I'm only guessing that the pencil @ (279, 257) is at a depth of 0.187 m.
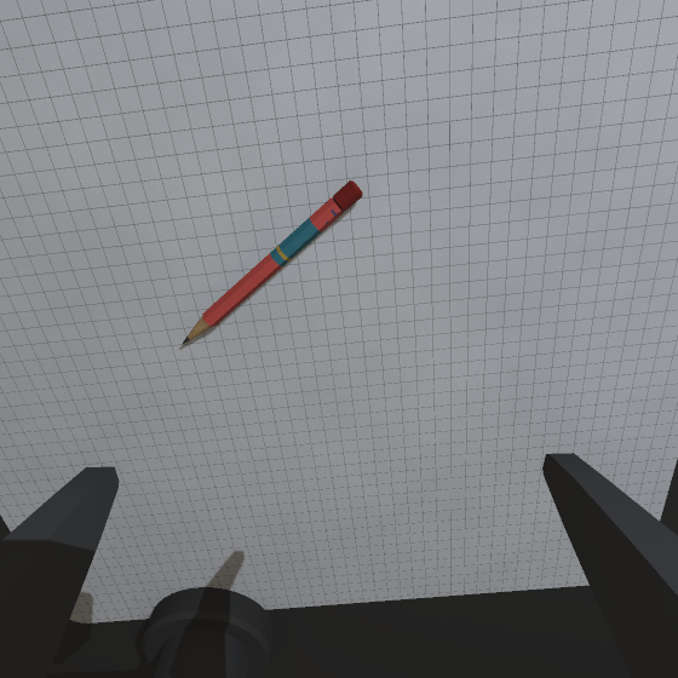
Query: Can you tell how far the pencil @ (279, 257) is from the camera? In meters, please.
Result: 0.208 m
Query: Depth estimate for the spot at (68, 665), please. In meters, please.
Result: 0.364 m
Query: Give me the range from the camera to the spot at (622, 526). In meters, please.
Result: 0.075 m
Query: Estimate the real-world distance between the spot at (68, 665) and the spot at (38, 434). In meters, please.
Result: 0.232 m
